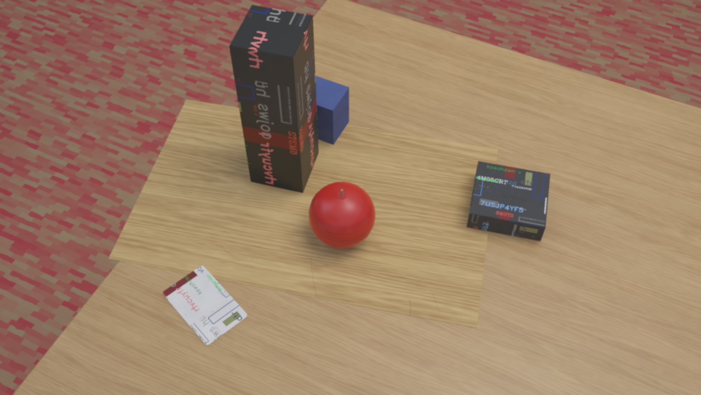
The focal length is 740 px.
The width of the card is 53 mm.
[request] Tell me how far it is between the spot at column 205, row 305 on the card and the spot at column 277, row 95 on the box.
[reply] 238 mm.
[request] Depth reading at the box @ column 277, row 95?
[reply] 778 mm.
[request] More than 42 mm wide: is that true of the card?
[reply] Yep.
